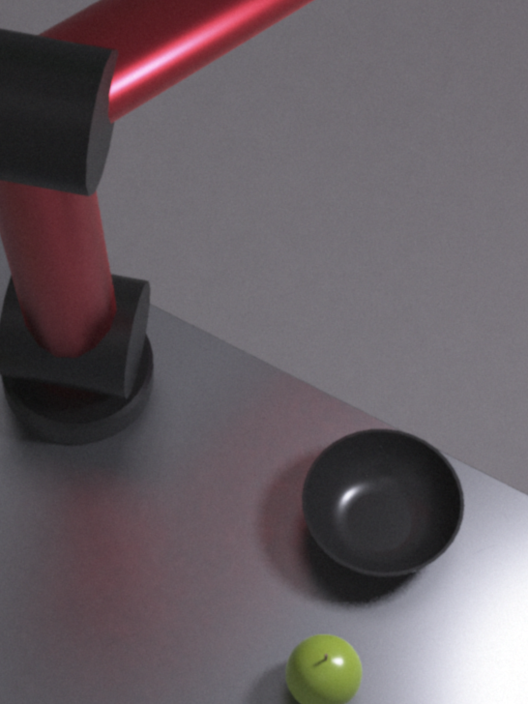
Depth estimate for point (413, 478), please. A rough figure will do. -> 210 centimeters
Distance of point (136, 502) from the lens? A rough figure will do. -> 210 centimeters
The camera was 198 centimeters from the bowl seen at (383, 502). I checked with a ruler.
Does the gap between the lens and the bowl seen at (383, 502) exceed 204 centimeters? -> No
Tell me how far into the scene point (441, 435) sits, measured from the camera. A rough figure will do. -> 279 centimeters
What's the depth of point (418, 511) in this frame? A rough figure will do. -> 198 centimeters
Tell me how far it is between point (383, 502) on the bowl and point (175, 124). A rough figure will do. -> 110 centimeters
